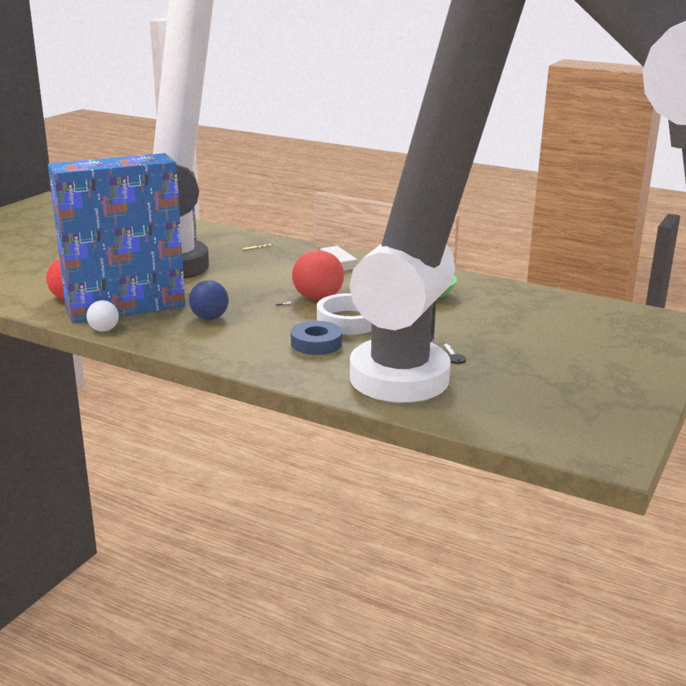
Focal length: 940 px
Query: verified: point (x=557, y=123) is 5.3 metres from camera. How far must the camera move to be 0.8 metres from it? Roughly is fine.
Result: Going by the figure you gave, it's 4.5 metres.
